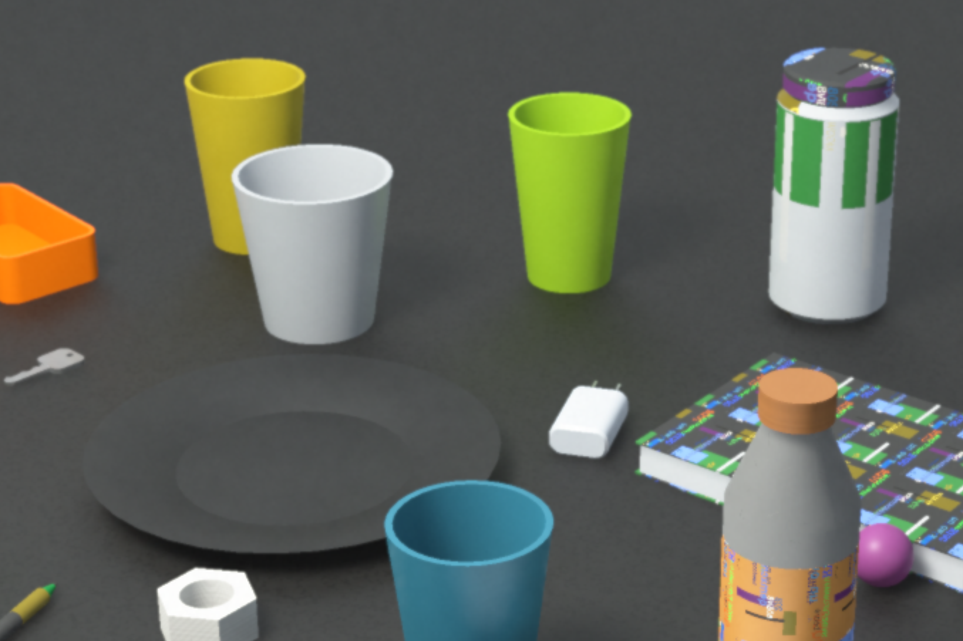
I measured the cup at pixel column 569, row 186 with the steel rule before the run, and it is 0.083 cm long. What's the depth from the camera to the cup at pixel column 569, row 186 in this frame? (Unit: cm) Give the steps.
0.083 cm can't be right, so I'll go by the picture.
Real size ~ 11.6 cm
Edges: (569, 94), (569, 292)
Apparent size = 292 - 94 = 198 px
Focal length ~ 2320 px
Depth = focal length * real size / apparent size = 2320 * 11.6 / 198 = 135.9 cm
